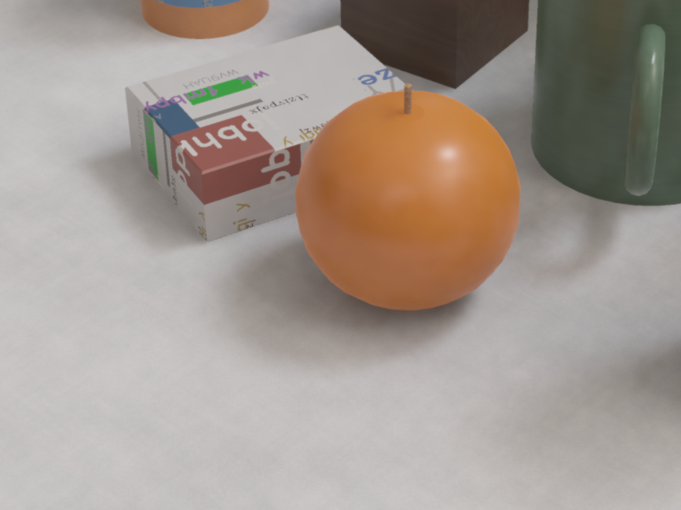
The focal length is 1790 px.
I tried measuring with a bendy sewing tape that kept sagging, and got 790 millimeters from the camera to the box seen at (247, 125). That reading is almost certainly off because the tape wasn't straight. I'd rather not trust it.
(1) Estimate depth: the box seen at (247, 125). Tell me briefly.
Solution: Approximately 647 millimeters.
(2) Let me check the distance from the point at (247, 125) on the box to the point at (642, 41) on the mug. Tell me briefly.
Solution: Just about 145 millimeters.
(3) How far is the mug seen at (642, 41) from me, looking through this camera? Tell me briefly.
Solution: I'd estimate 598 millimeters.
